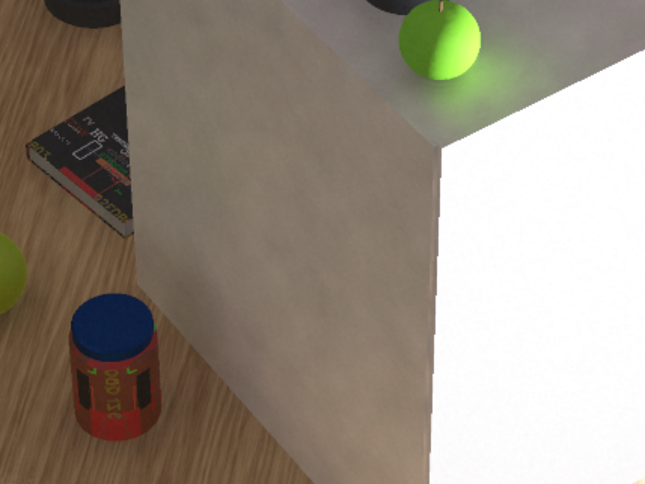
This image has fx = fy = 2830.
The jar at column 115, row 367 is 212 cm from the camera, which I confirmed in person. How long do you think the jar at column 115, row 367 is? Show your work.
Distance = 212.0 cm (as stated)
Endpoints: (110, 293), (119, 440)
Apparent size = √((119 − 110)² + (440 − 293)²) = 147 px
Real size = distance × apparent size ÷ focal length = 212.0 × 147 ÷ 2830 = 11.0 cm
